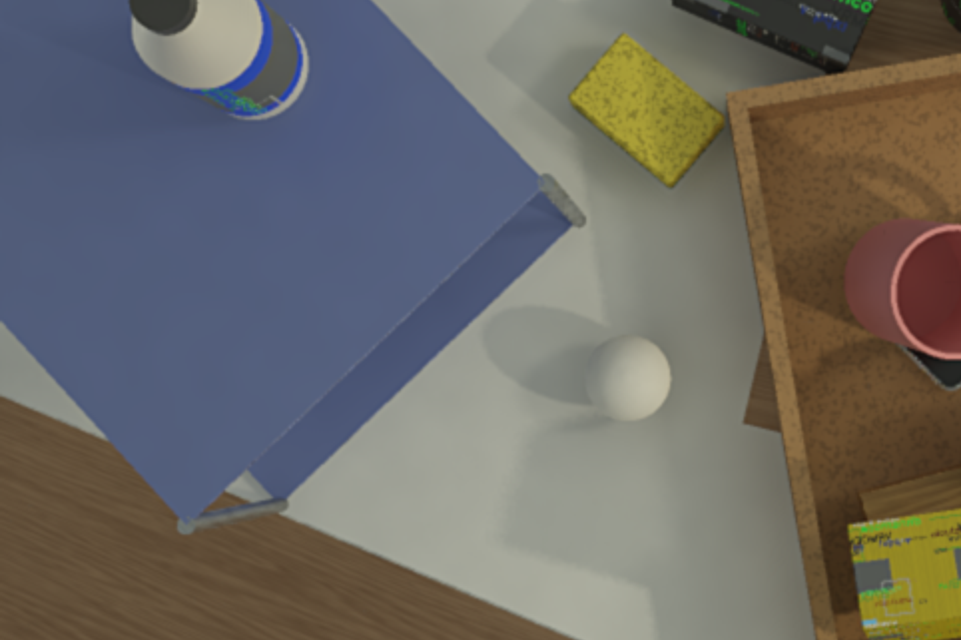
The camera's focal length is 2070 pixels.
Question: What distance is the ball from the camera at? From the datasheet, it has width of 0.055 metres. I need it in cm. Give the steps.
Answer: Actual size = 5.5 cm (given)
Opposite edges: (585, 377), (668, 377)
Size in pixels = 668 - 585 = 83 px
Depth = focal length * actual size / size in pixels = 2070 * 5.5 / 83 = 137.2 cm
